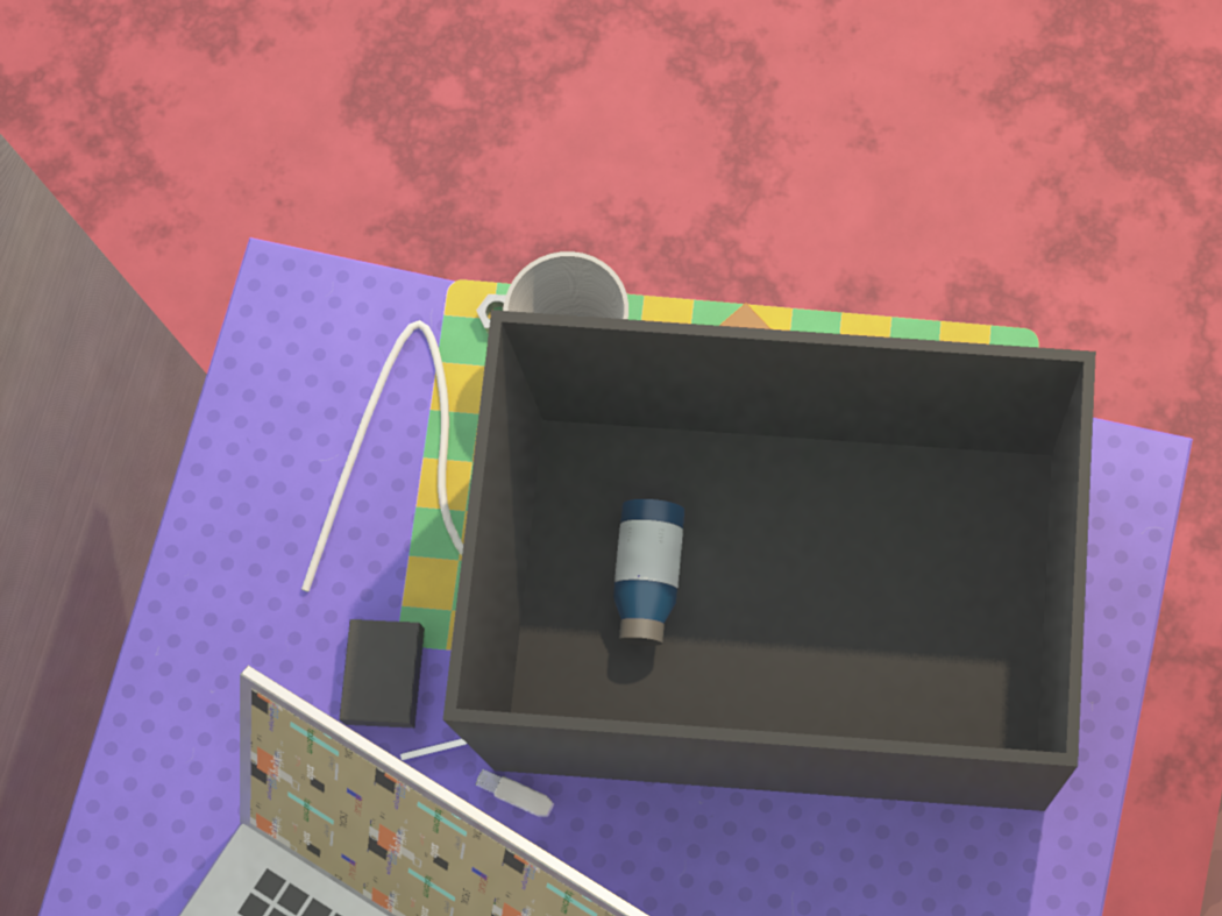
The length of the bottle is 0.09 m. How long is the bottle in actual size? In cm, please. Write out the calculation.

Physical span = 9.0 cm (given)
So the length is 9.0 cm.
